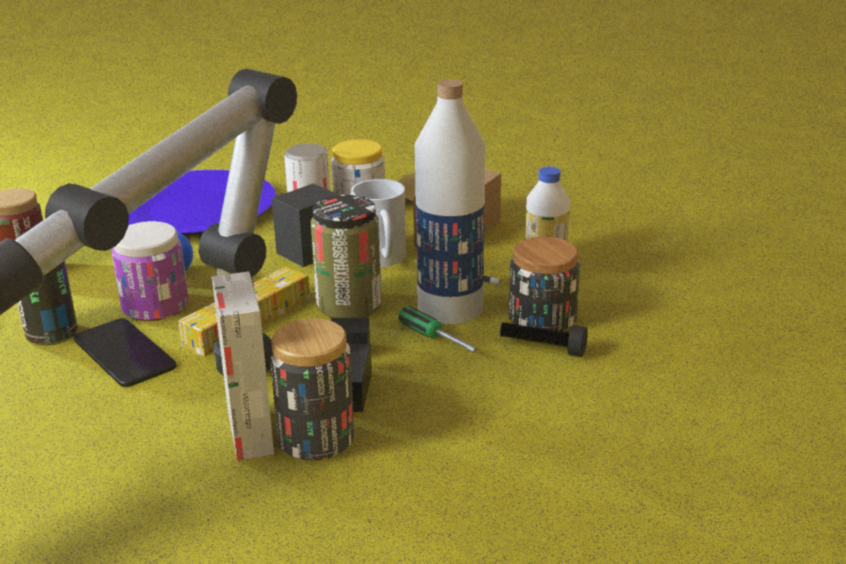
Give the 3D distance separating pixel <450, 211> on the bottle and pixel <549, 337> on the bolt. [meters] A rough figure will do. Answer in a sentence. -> The 3D distance between pixel <450, 211> on the bottle and pixel <549, 337> on the bolt comes to 0.2m.
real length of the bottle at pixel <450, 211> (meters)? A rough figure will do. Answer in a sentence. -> The true length of the bottle at pixel <450, 211>, not its pixel size, is 0.3m.
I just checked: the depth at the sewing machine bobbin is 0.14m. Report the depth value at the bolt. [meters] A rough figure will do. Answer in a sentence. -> In camera coordinates, the bolt has a depth of 1.3m.
